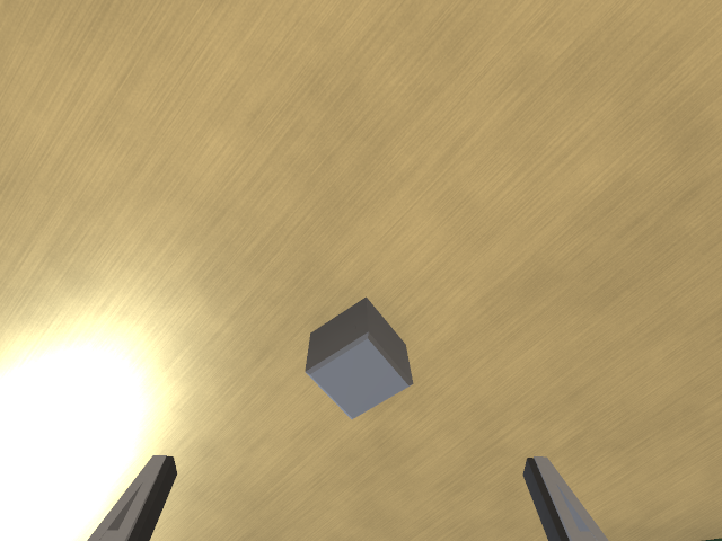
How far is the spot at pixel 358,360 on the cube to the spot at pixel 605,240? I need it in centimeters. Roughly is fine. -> 11 cm
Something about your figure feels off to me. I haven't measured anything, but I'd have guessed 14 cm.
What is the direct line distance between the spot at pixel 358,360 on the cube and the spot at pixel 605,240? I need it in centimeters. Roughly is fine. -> 11 cm
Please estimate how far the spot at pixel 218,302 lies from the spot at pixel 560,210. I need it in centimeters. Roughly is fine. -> 14 cm
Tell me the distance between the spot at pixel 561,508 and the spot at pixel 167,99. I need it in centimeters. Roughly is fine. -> 17 cm
